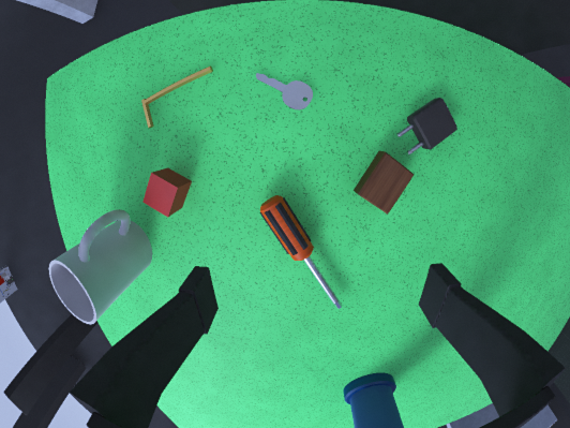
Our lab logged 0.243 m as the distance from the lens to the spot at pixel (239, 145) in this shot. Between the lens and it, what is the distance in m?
0.243 m
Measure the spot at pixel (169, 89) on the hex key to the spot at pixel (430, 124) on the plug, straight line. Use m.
About 0.289 m
